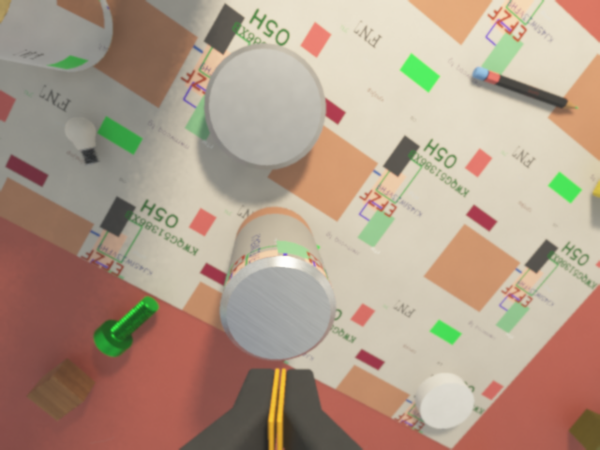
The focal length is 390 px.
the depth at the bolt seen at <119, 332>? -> 0.32 m.
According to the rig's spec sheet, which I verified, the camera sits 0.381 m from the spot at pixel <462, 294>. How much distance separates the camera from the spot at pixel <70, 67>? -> Depth: 0.272 m.
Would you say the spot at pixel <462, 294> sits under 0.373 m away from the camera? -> no
